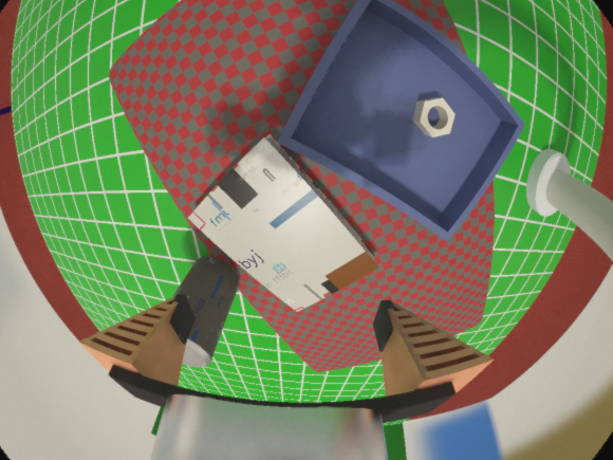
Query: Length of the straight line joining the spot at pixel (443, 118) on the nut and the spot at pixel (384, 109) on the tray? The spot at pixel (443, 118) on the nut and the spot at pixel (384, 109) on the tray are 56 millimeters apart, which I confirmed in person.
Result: 56 millimeters
